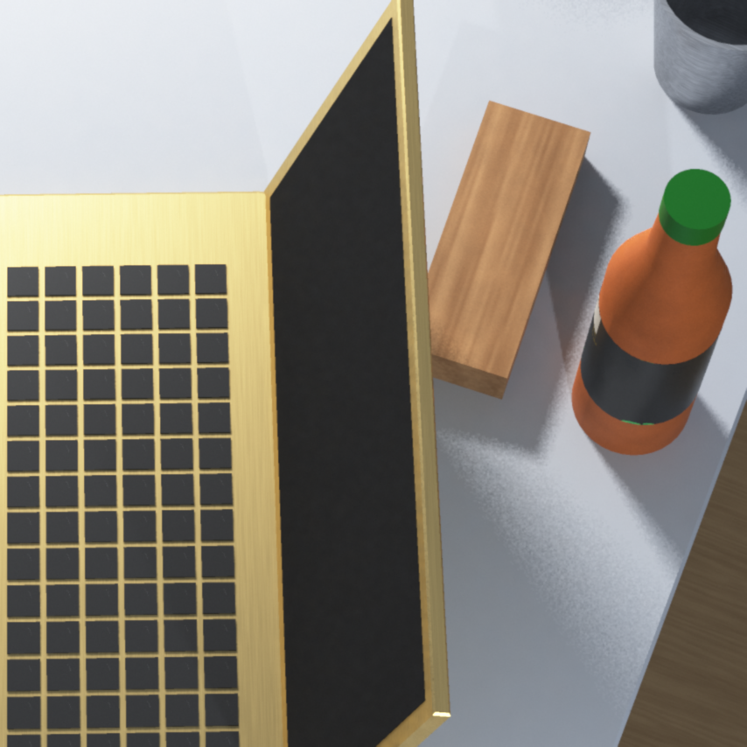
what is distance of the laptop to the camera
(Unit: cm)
177 cm
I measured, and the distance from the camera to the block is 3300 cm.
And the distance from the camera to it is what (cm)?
About 181 cm, going by the photo. Is 3300 cm a typo?
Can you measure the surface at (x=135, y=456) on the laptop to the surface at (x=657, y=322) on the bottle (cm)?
28 cm
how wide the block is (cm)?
5 cm
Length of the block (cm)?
15 cm
